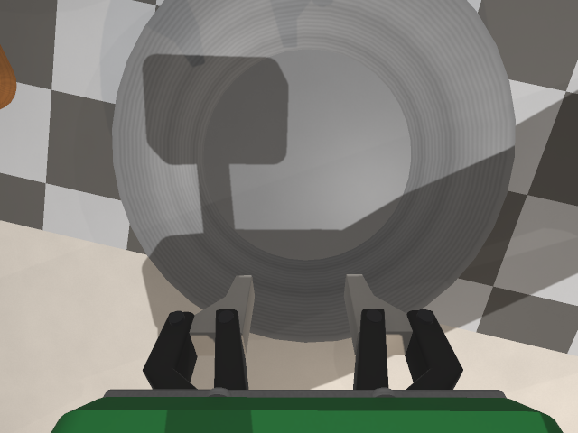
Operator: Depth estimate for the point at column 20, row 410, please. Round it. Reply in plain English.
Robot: The depth at the point at column 20, row 410 is 0.2 metres.
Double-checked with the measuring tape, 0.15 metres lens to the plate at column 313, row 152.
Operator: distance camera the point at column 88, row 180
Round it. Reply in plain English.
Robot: Relative to the camera, the point at column 88, row 180 sits at a depth of 0.16 metres.
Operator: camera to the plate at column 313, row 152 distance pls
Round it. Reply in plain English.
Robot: The z-distance from the camera to the plate at column 313, row 152 is 0.15 metres.
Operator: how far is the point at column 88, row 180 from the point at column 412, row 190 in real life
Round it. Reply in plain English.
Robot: A straight line from the point at column 412, row 190 to the point at column 88, row 180 would be 0.18 metres long.
